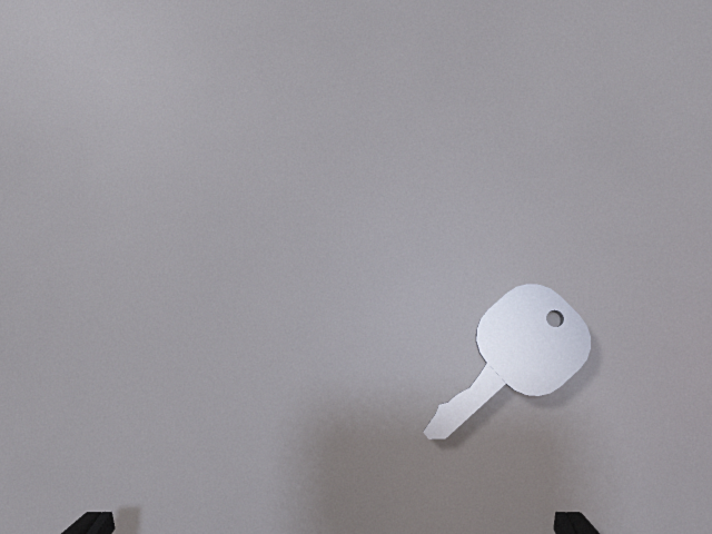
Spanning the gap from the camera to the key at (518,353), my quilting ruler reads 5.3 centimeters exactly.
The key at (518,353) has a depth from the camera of 5.3 centimeters.
